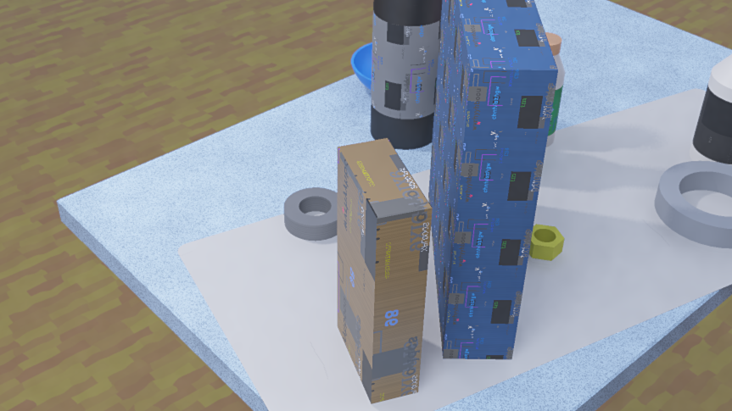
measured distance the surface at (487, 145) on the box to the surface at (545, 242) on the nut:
25 cm
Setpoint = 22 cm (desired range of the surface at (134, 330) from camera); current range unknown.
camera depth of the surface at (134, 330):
195 cm
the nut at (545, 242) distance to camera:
87 cm
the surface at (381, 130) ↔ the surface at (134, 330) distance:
112 cm
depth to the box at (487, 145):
64 cm
